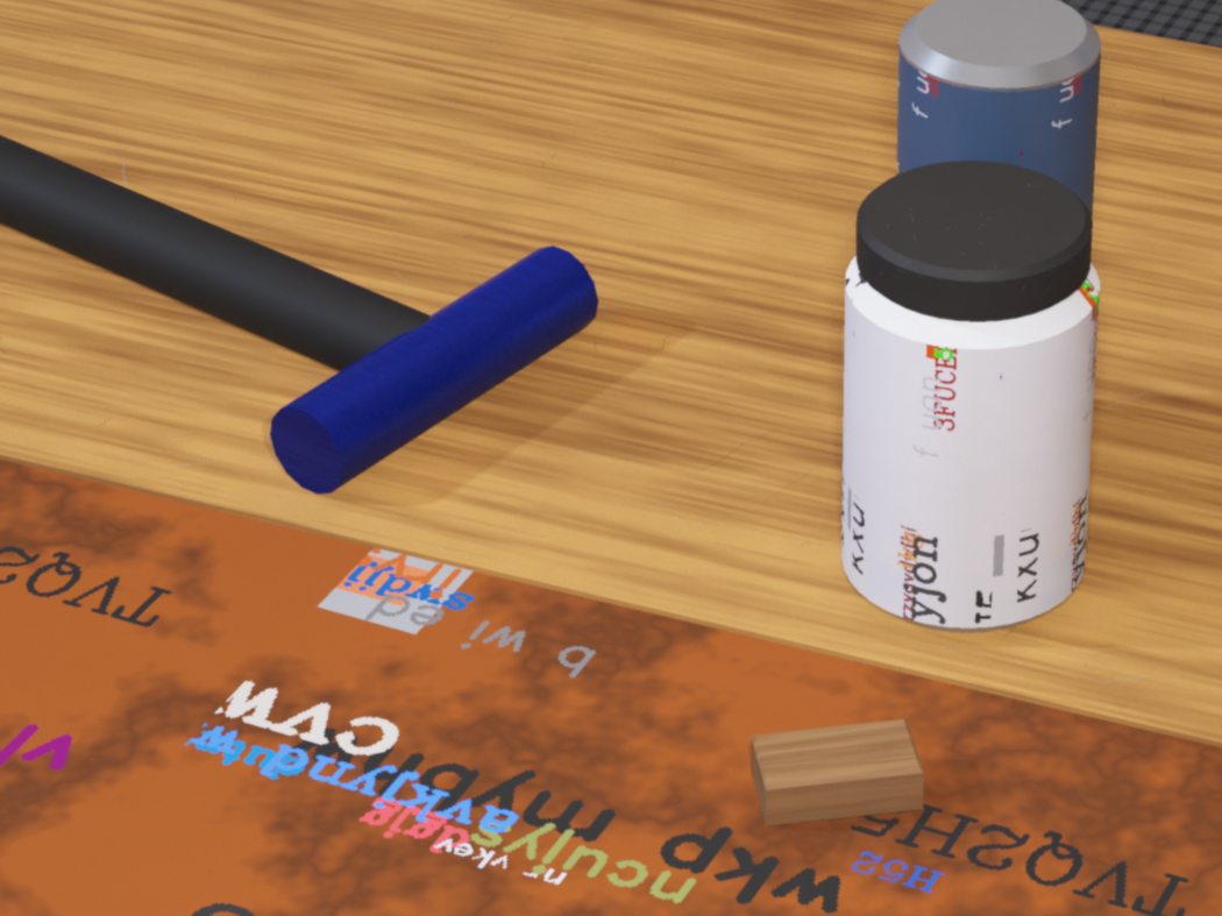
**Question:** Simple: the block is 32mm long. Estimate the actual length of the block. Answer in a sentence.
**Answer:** It's 32mm long.

